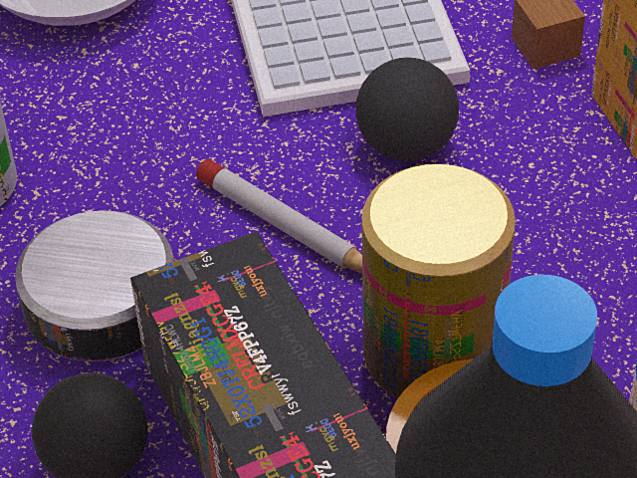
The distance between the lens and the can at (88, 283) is 86 centimetres.
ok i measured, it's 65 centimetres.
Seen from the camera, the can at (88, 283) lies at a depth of 65 centimetres.
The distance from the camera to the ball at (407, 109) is 70 centimetres.
